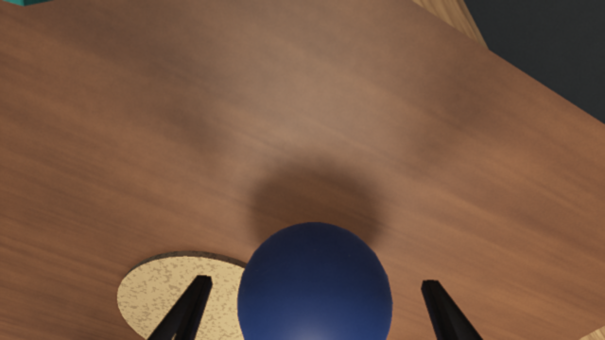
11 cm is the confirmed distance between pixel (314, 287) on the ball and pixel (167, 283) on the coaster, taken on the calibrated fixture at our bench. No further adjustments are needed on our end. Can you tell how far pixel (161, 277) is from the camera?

18.5 cm from the camera.

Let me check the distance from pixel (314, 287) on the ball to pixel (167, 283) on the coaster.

Straight line: 11 cm.

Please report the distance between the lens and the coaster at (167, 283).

18.8 cm.

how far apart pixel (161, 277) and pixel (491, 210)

17.2 cm

